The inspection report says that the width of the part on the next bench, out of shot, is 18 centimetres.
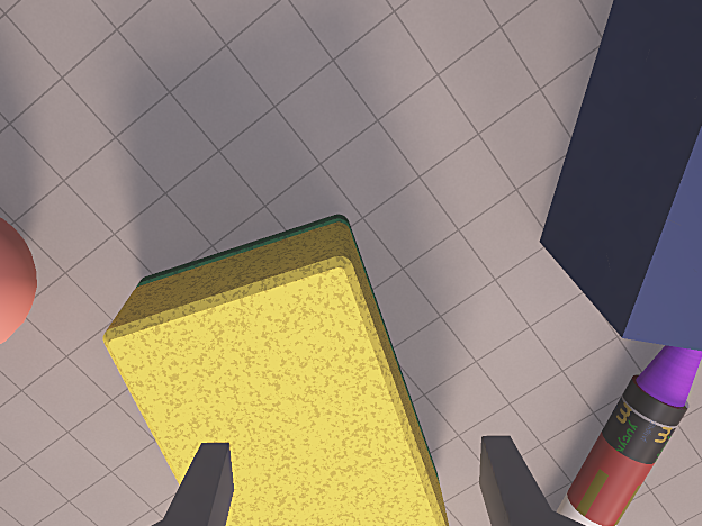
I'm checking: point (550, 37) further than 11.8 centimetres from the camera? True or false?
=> true
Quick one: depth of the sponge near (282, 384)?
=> approximately 16.3 centimetres
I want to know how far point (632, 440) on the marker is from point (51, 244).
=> approximately 17.5 centimetres
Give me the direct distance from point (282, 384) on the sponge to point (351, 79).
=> approximately 7.9 centimetres
